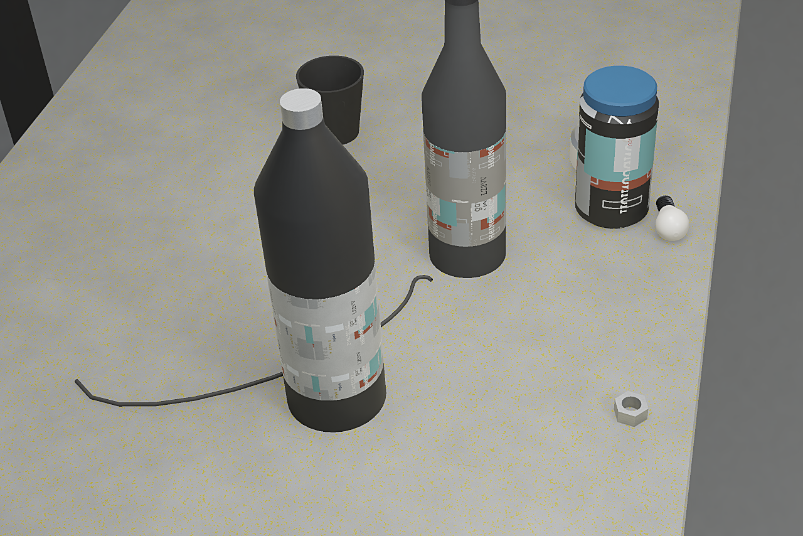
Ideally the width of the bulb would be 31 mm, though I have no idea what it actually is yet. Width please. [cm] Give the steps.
Distance from the camera ≈ 125.2 cm
Edges: (657, 218), (687, 218)
Apparent size = 687 − 657 = 30 px
Focal length ≈ 1280 px
Physical size = distance from the camera × apparent size ÷ focal length = 125.2 × 30 ÷ 1280 = 2.9 cm
